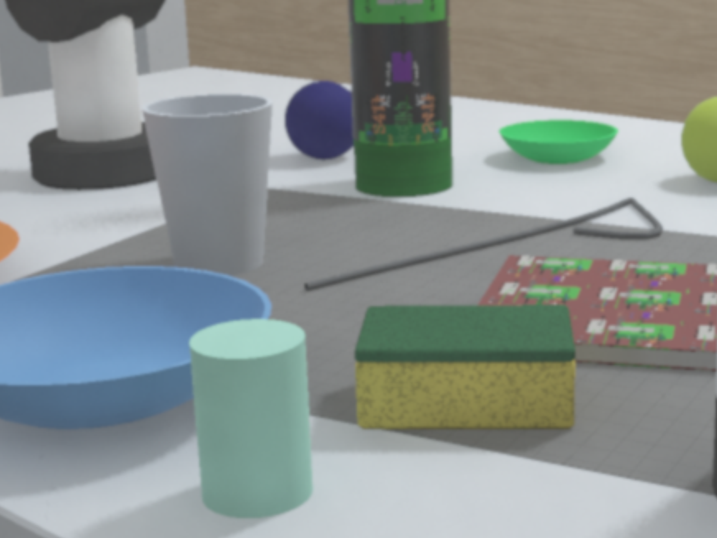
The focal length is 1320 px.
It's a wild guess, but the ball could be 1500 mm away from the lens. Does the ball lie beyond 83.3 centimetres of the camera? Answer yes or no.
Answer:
yes
